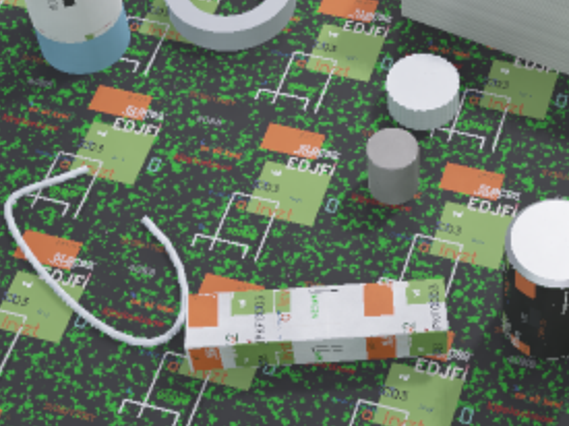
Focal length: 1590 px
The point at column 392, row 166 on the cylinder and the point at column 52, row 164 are 28.2 cm apart.
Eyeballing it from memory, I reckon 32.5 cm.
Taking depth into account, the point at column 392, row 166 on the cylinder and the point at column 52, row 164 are 28.2 cm apart.
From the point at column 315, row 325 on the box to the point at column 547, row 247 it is 18.2 cm.
